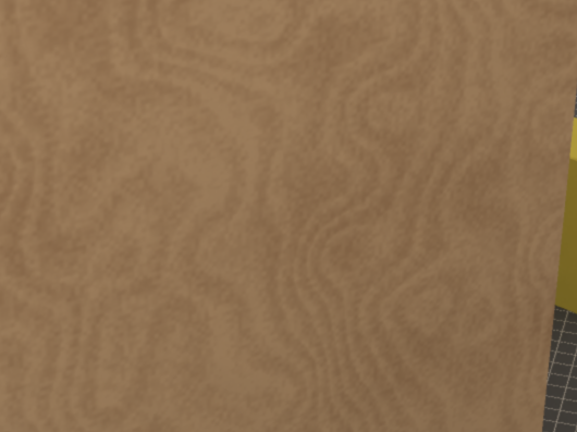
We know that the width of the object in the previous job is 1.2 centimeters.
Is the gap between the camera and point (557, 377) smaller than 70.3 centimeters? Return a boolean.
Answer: false
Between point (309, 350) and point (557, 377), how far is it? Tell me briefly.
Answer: Around 25.7 centimeters.
